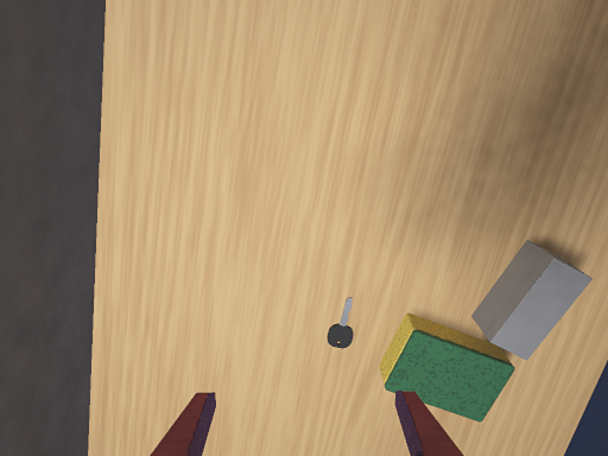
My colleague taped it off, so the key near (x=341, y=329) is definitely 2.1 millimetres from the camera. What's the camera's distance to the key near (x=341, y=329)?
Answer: About 432 millimetres, going by the photo. Is 2.1 millimetres a typo?
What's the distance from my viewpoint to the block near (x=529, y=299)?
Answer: 370 millimetres
